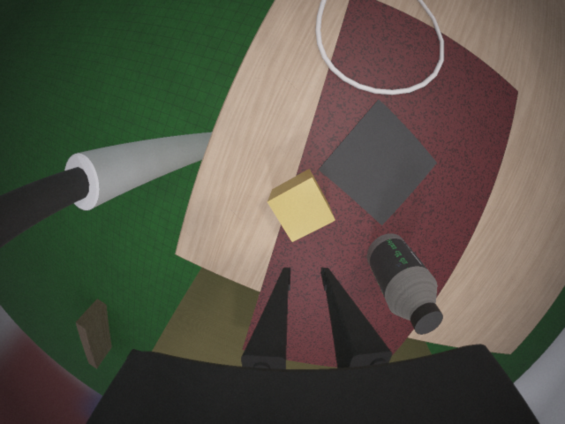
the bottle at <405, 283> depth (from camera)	203 mm
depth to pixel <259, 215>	293 mm
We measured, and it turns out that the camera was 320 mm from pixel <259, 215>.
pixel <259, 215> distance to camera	320 mm
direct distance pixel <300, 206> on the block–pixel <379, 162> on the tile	121 mm
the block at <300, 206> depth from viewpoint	255 mm
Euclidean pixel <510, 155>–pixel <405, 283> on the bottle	301 mm
